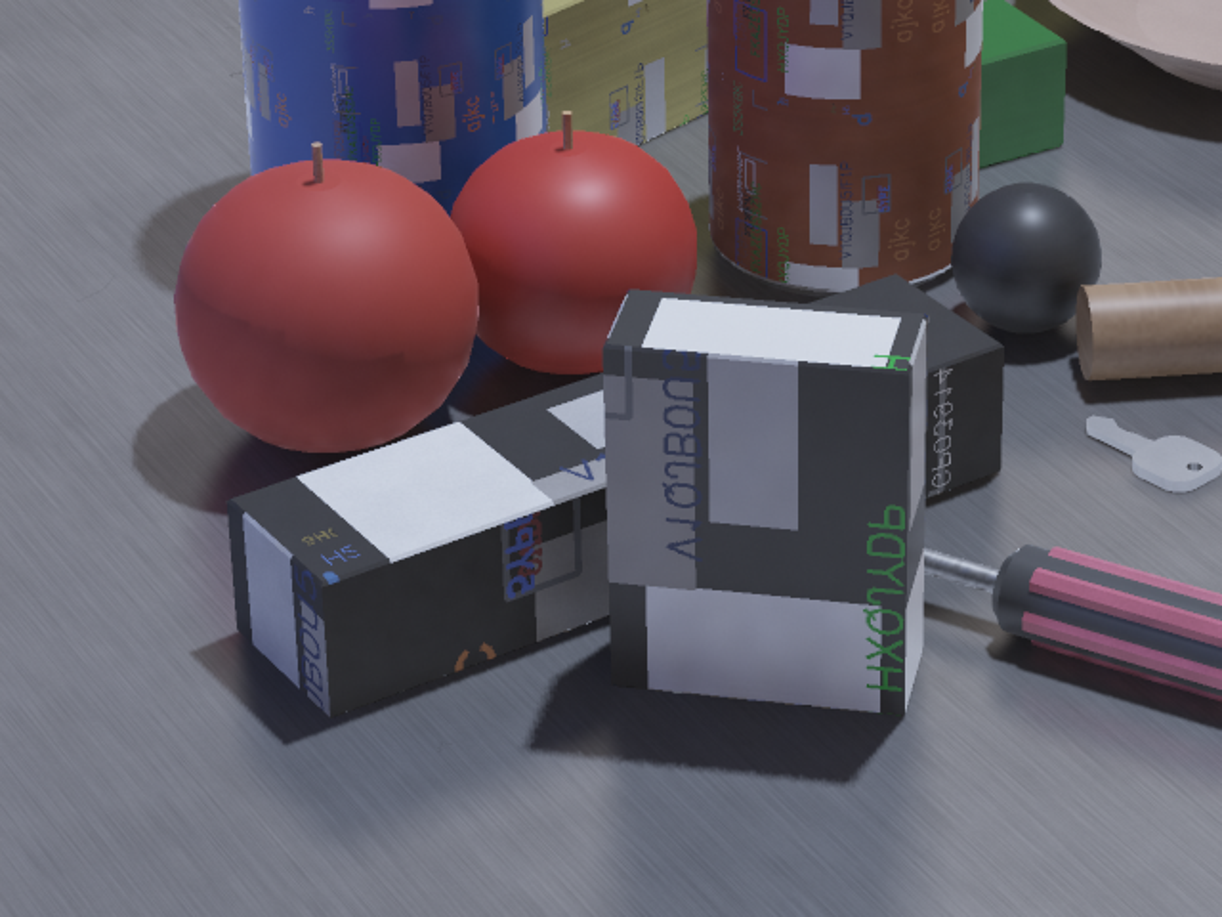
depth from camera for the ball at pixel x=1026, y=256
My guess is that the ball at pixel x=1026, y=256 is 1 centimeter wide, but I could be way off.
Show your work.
Real size: about 3.9 cm
Opposite edges: (973, 310), (1078, 205)
Size in the image = sqrt((1078 - 973)^2 + (310 - 205)^2) = 148 px
Focal length: about 4310 px
Depth = focal length * real size / size in the image = 4310 * 3.9 / 148 = 113.6 cm
